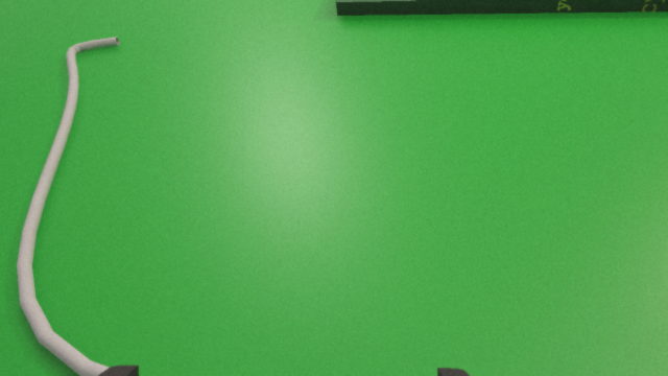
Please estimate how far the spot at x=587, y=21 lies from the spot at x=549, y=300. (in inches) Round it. 8 inches
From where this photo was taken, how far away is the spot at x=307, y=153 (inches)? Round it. 10 inches
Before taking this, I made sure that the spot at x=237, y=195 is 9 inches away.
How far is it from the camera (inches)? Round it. 9 inches
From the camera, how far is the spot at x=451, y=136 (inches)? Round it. 10 inches
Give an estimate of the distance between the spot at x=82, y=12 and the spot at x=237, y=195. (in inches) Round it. 10 inches
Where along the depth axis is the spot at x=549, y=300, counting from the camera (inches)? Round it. 7 inches
